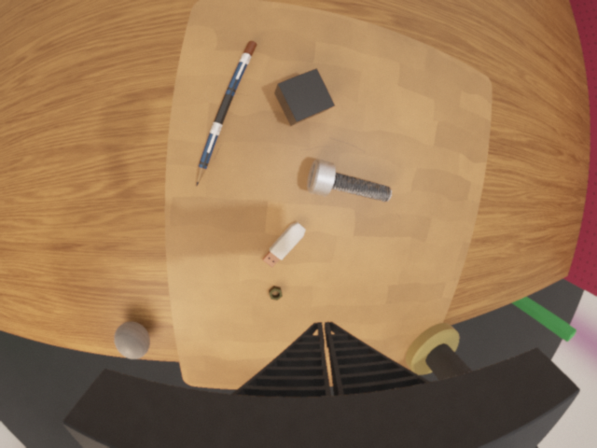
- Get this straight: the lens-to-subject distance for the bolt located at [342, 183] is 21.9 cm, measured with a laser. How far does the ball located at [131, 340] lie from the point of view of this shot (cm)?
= 21.2
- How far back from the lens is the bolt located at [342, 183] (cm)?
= 21.9
